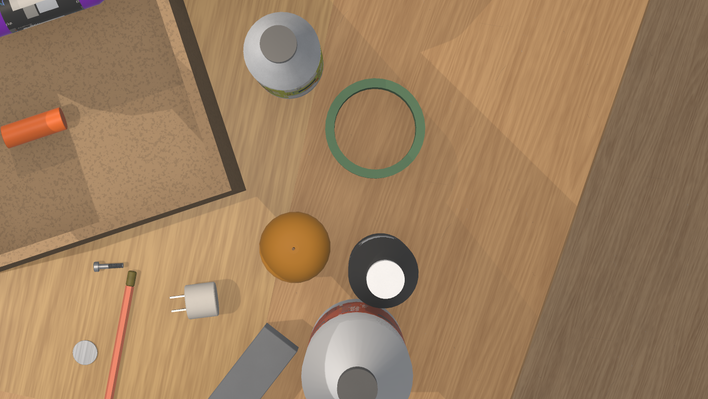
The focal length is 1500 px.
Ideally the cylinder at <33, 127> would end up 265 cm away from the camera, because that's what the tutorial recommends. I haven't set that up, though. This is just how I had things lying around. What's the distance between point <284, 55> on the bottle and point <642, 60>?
108 cm
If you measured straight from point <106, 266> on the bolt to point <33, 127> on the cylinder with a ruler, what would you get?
15 cm
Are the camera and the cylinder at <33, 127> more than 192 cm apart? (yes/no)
no
